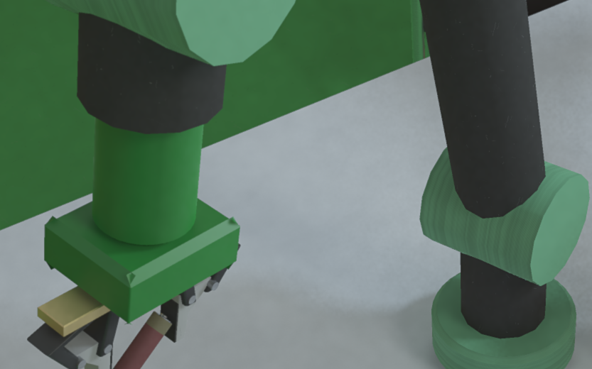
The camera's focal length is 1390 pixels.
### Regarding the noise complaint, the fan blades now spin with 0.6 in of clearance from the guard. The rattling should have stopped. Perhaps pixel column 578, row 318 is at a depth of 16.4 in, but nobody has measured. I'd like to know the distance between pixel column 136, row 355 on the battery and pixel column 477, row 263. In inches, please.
~14.1 in

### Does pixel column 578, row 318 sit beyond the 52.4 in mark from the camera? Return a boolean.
false

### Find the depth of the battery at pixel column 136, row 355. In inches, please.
~25.1 in

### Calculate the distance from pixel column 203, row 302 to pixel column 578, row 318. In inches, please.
~11.1 in

